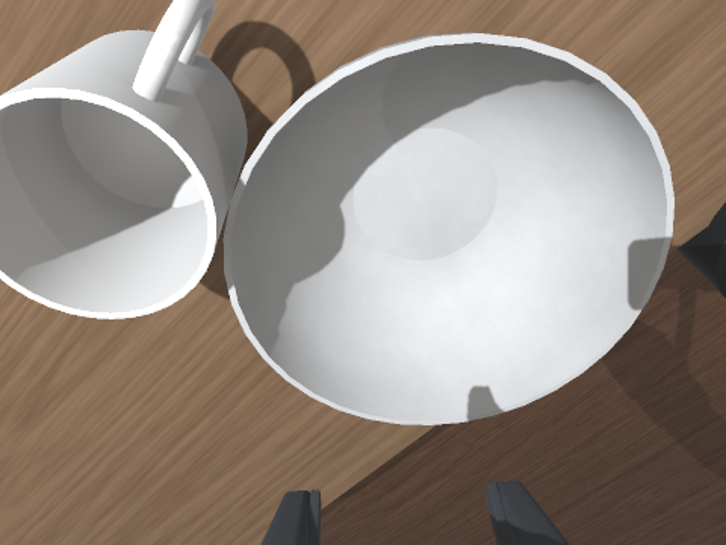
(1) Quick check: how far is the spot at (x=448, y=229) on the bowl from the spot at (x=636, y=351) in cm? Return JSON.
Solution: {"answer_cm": 126.8}
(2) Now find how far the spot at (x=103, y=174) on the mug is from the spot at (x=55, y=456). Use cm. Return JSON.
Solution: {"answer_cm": 22.9}
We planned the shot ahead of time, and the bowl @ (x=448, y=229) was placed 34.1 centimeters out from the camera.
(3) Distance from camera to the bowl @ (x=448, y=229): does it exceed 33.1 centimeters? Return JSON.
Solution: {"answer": true}
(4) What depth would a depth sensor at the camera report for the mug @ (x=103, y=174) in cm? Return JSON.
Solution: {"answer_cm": 31.1}
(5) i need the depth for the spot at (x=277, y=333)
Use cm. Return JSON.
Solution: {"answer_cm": 30.1}
